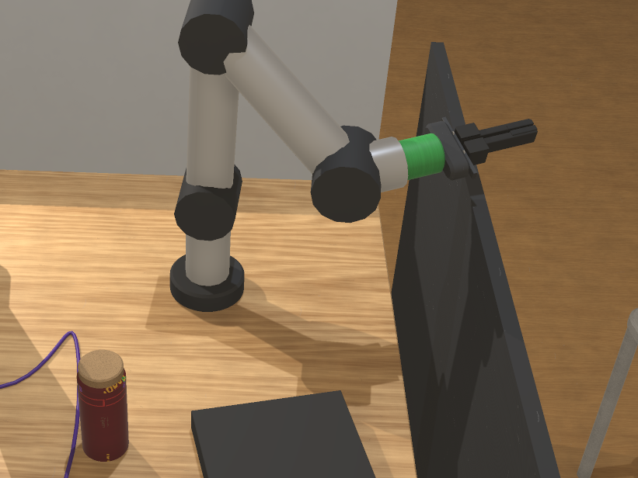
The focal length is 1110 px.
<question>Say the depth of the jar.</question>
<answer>4.5 feet</answer>
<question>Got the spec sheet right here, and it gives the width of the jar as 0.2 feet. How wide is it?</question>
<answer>0.2 feet</answer>
